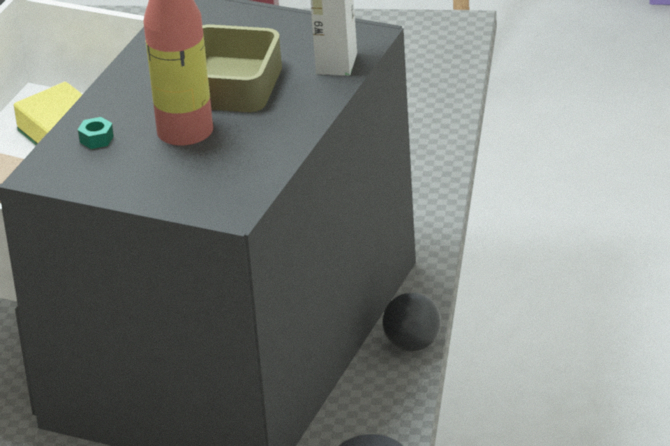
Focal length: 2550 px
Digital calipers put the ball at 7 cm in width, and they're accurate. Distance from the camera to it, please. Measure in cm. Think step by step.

Actual size ≈ 7.0 cm (from the question)
Endpoints: (382, 321), (440, 321)
Apparent size = 440 - 382 = 58 px
Distance from the camera = focal length · actual size / apparent size = 2550 · 7.0 / 58 = 307.8 cm
